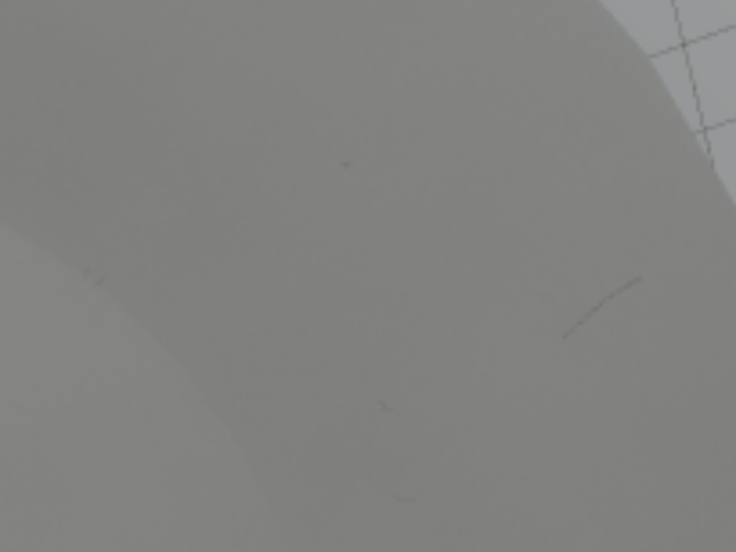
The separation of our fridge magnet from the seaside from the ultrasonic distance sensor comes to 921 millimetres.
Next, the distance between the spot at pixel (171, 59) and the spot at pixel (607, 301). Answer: About 44 millimetres.
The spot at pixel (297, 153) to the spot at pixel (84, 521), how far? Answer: About 44 millimetres.
